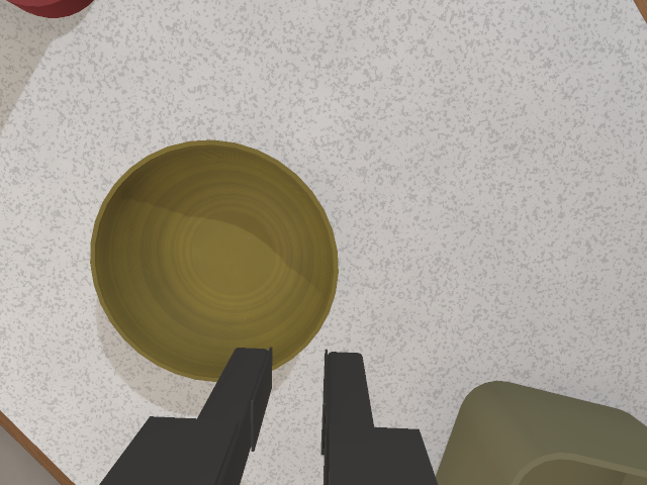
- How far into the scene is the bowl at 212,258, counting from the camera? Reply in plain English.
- The bowl at 212,258 sits about 11 inches away.
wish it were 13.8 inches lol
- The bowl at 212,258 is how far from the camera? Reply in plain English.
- The camera is 11 inches from the bowl at 212,258.
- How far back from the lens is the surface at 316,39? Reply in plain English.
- Its depth is about 10.1 inches.
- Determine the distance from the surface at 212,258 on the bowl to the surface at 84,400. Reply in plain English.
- That's roughly 6.8 inches.
